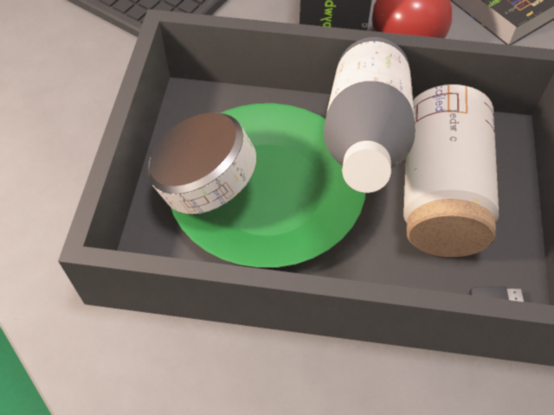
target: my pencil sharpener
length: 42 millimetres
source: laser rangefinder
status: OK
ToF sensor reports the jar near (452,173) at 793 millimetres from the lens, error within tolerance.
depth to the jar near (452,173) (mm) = 793
